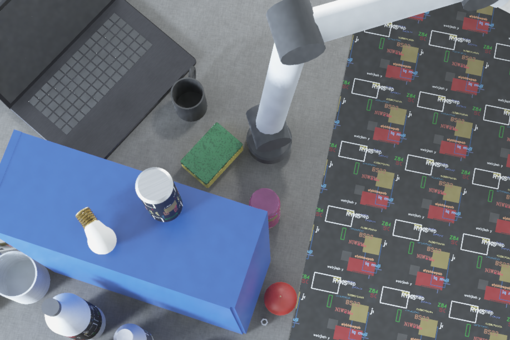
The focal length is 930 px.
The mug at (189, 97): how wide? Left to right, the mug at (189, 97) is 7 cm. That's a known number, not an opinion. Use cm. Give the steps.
Physical size: about 7.0 cm (from the question)
Answer: 7.0 cm
